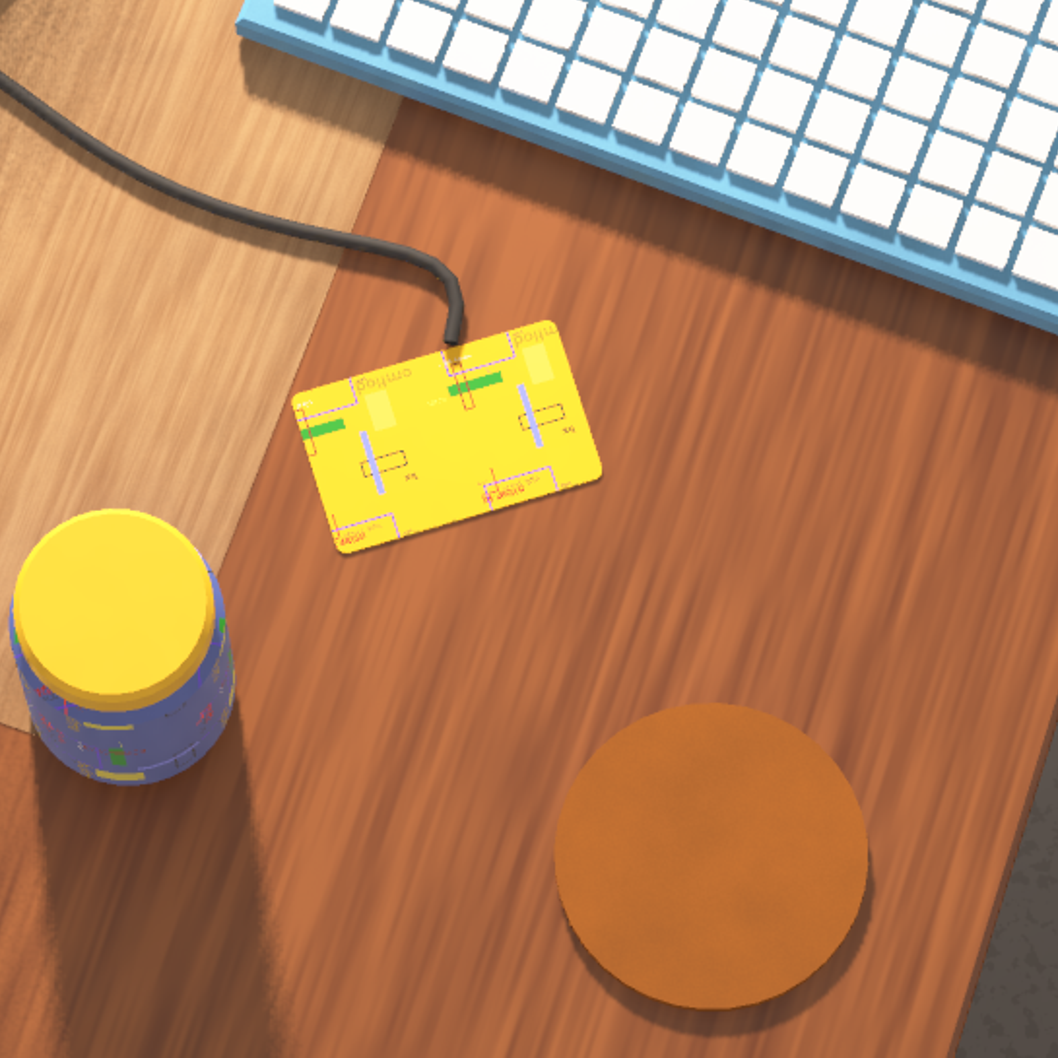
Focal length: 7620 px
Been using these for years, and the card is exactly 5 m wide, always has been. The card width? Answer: I think there's been a mix-up: it looks like 5 cm, not 5 m.
